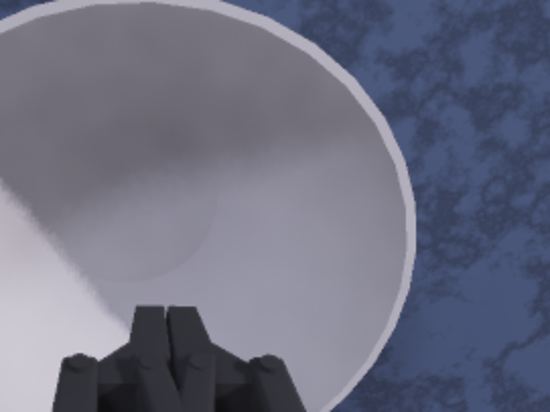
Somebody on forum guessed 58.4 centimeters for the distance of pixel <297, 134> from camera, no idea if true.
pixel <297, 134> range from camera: 22.8 centimeters
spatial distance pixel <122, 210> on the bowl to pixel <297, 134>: 7.4 centimeters
